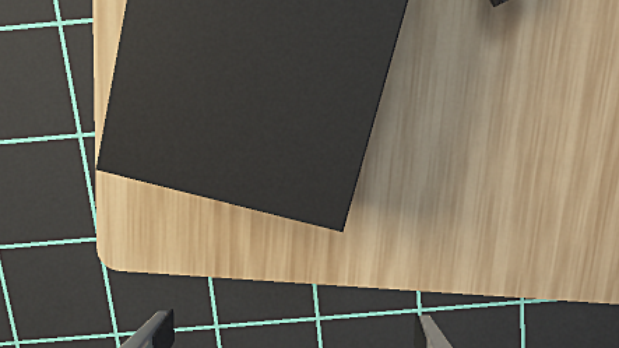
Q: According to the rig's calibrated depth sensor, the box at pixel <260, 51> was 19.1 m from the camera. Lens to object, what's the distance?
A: It looks closer to 19.1 centimeters, so I'd double-check that 19.1 m.
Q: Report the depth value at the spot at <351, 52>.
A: ~19 centimeters
